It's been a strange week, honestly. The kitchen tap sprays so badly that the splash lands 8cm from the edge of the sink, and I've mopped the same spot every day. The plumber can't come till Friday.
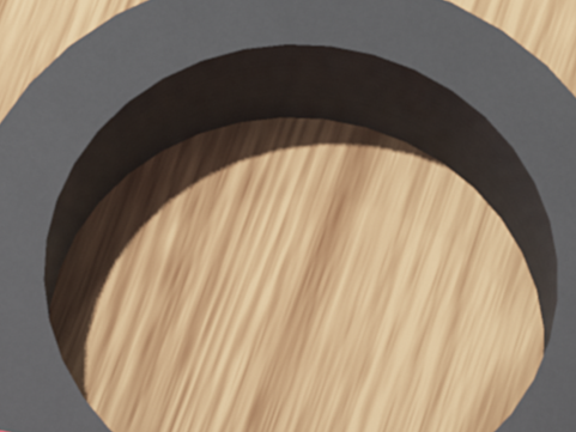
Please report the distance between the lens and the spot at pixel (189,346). It's about 63cm away.
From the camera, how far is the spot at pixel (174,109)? About 63cm from the camera.
